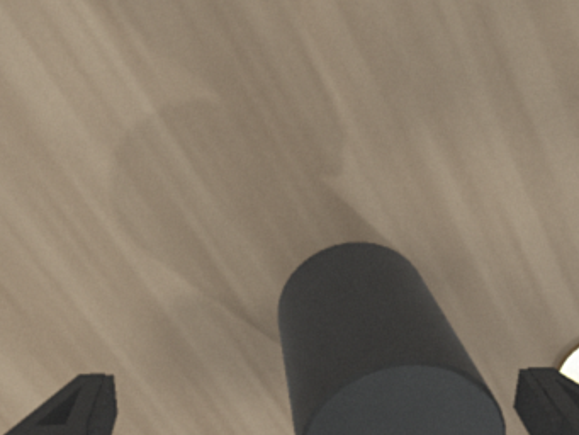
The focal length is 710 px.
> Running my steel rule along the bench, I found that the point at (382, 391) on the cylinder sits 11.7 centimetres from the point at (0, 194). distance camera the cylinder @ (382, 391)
14.7 centimetres
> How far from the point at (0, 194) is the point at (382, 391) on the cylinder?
11.7 centimetres
